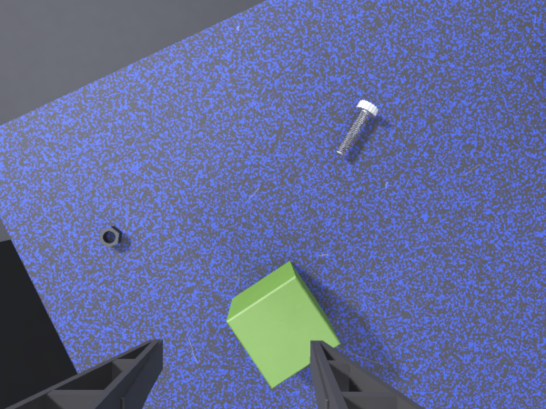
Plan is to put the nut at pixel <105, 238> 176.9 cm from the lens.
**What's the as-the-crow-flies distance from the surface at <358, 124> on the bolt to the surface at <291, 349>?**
15.3 cm.

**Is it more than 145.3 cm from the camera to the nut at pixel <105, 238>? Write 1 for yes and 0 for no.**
0

